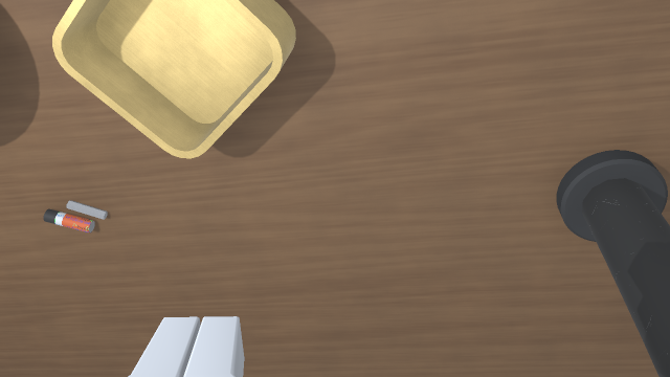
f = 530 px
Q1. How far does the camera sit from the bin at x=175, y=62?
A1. About 475 millimeters.

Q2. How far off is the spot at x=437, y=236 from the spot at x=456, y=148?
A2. About 101 millimeters.

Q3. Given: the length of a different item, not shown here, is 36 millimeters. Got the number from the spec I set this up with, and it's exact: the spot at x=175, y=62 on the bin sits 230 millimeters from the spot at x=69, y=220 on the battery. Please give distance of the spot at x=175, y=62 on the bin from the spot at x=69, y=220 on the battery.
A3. 230 millimeters.

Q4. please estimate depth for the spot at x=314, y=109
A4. About 493 millimeters.

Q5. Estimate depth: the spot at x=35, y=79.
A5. About 509 millimeters.

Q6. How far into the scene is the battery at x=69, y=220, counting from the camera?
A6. About 581 millimeters.

